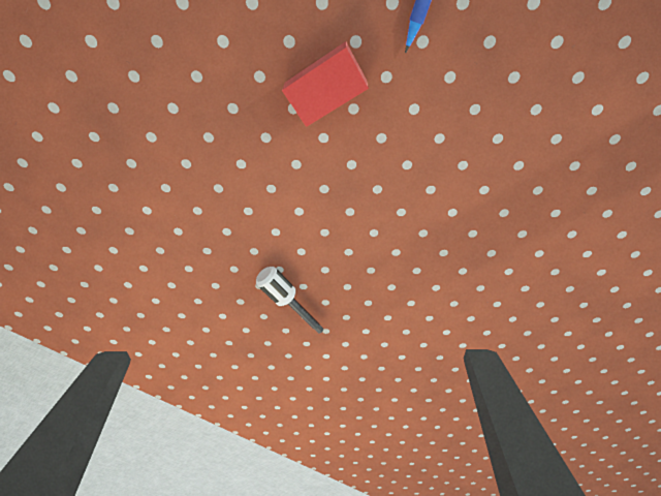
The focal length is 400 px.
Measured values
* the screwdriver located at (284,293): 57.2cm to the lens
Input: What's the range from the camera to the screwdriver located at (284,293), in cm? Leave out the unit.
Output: 57.2
